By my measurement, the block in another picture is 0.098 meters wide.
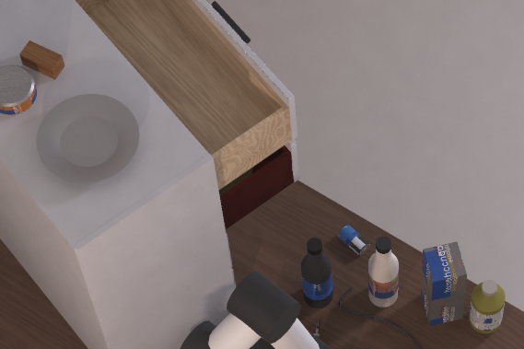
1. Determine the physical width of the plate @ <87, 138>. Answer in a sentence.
The span of the plate @ <87, 138> from edge to edge is 0.17 meters.
